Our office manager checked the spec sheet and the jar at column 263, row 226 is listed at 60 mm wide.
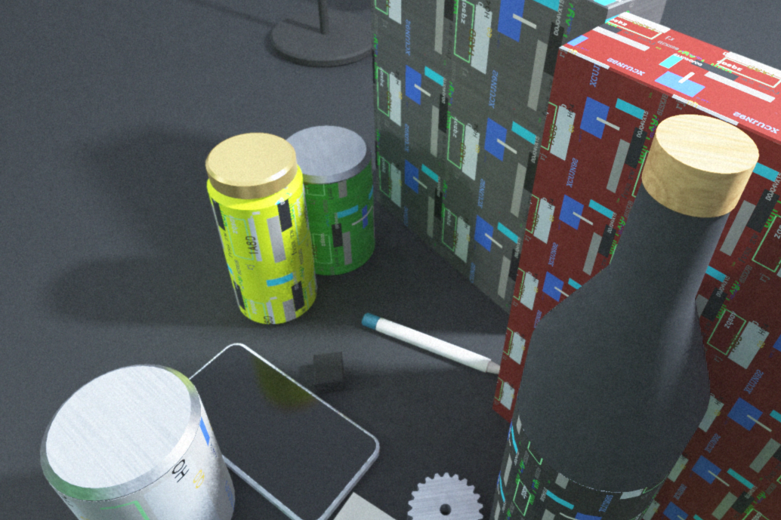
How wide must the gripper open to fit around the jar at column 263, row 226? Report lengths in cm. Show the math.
Physical span ≈ 6.0 cm (given)
There's nothing to calculate: the width is 6.0 cm.
